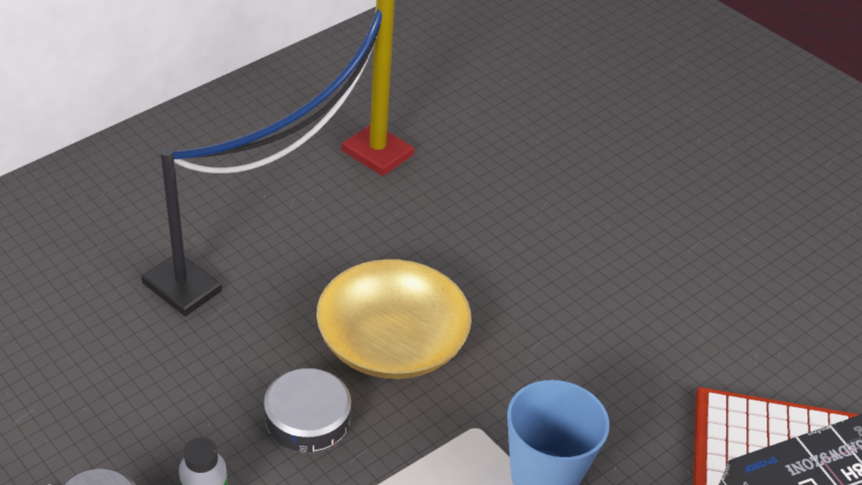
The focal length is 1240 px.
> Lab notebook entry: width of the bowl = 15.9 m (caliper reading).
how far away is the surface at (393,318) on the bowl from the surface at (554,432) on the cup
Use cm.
22.3cm
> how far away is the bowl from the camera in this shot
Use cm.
132.1cm
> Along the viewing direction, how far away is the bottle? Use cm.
111cm
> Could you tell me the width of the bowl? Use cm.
About 15.9cm, going by the photo. Is 15.9 m a typo?
